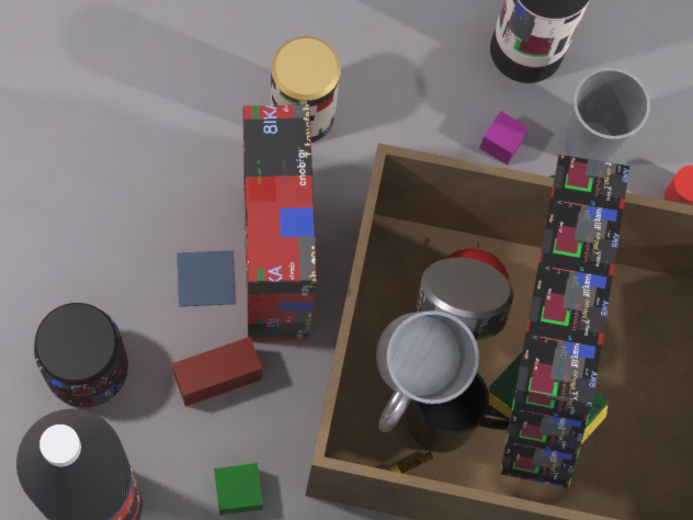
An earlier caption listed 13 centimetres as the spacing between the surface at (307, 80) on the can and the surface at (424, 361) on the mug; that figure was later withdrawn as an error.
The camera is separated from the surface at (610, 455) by 156 centimetres.
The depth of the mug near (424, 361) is 145 centimetres.
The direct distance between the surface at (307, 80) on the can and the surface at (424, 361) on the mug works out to 29 centimetres.
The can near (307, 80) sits 153 centimetres from the camera.
